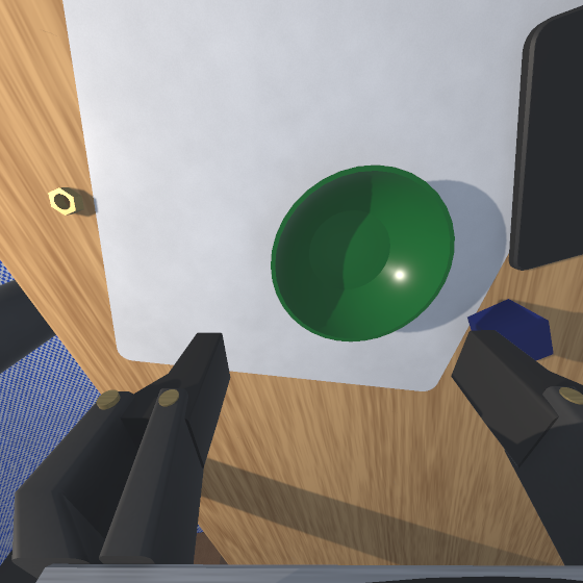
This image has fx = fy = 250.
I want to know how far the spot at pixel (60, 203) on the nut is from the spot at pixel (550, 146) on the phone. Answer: 34.1 cm
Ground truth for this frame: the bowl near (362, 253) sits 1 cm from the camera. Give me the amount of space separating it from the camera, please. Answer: About 19.9 cm, going by the photo. Is 1 cm a typo?
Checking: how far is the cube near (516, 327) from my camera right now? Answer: 19.9 cm
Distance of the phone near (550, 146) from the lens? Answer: 16.7 cm
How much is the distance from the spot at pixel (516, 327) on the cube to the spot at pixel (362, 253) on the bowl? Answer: 13.7 cm
